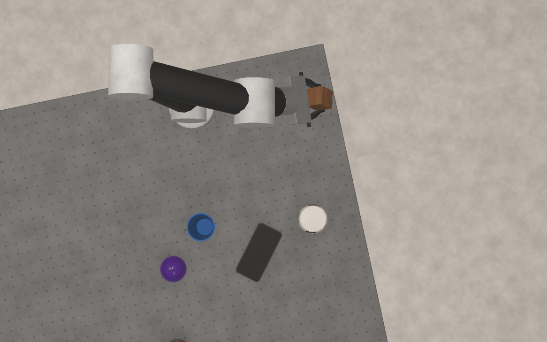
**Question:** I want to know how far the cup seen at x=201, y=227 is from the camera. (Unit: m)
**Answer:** Somewhere near 1.95 m.

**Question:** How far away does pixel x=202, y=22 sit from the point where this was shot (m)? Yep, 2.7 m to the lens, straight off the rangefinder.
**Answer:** That's given as 2.7 m.

